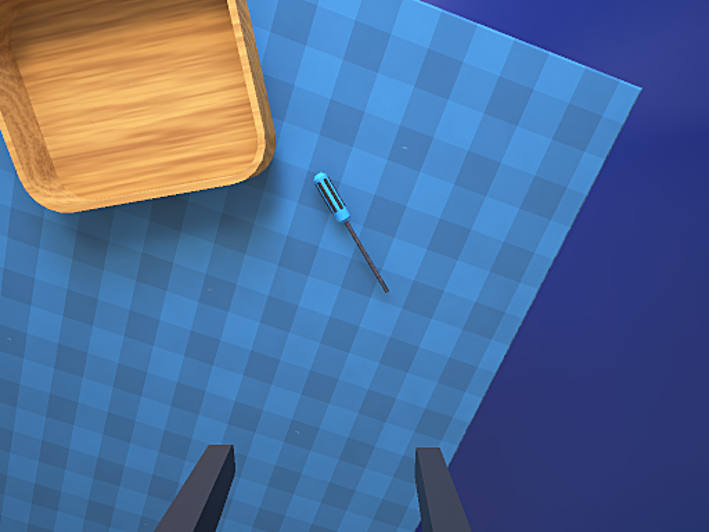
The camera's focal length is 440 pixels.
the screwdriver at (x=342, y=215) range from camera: 32.4 centimeters.
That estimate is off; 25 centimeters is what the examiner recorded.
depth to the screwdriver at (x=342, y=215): 25 centimeters.
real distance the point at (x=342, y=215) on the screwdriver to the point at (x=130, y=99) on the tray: 13.3 centimeters.
